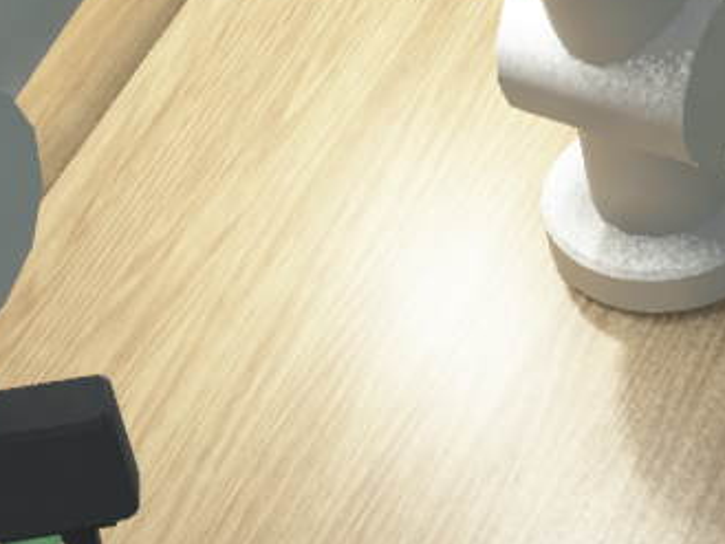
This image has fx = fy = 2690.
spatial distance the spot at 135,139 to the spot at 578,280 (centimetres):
34
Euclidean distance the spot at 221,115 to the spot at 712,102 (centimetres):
40
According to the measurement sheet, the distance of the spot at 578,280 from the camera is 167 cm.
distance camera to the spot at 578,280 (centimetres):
167
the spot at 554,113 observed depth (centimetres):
159
